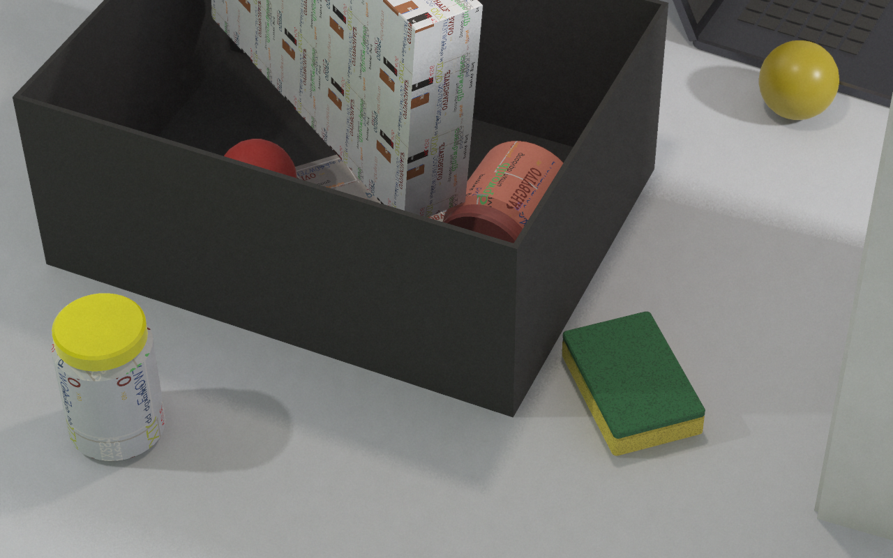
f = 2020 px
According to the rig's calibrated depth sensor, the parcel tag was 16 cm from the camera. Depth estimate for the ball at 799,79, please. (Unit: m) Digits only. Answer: 1.67
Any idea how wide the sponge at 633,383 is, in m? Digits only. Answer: 0.07
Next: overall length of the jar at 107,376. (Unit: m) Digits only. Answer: 0.12
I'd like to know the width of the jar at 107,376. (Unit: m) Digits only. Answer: 0.07
